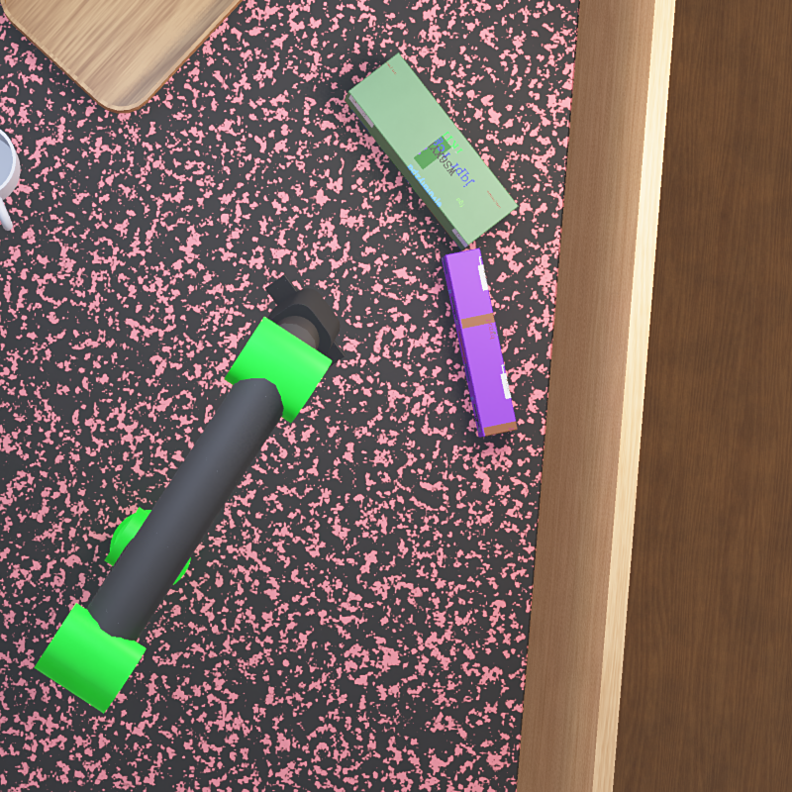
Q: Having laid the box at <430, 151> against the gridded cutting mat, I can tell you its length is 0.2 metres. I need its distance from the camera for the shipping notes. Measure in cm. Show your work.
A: Physical span = 20.0 cm (as stated)
Endpoints: (369, 74), (489, 228)
Apparent span = sqrt((489 - 369)^2 + (228 - 74)^2) = 195 px
Focal length ≈ 2840 px
Distance = focal length * physical span / apparent span = 2840 * 20.0 / 195 = 291.3 cm
